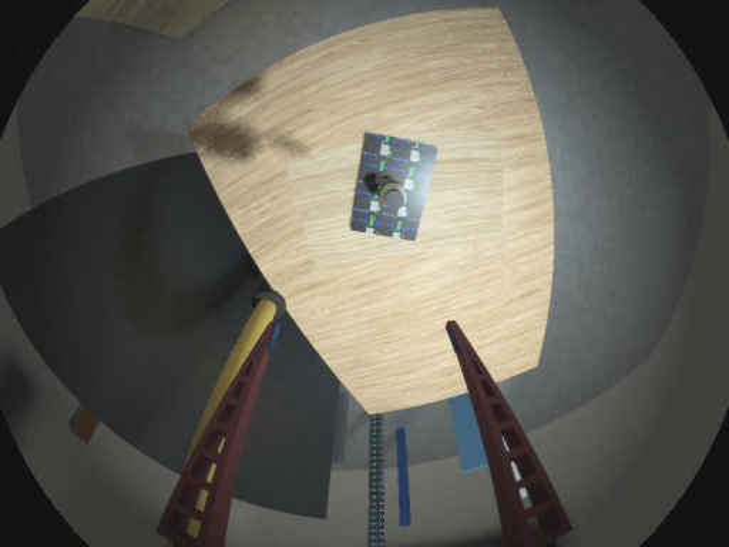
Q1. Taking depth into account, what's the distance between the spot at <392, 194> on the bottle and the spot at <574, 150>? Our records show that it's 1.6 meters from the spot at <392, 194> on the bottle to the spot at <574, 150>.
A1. 1.6 meters

